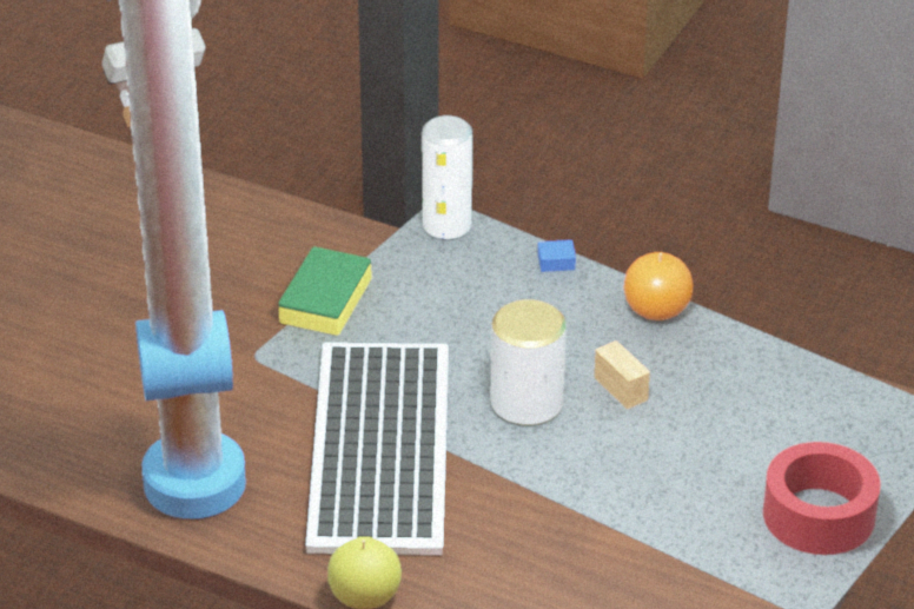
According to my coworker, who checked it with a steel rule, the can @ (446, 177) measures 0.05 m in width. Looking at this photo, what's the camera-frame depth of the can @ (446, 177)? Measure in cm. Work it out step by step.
Real size = 5.0 cm (your figure)
Edges: (423, 177), (470, 177)
Size in pixels = 470 - 423 = 47 px
Focal length ≈ 2650 px
Distance = focal length × real size / size in pixels = 2650 × 5.0 / 47 = 281.9 cm
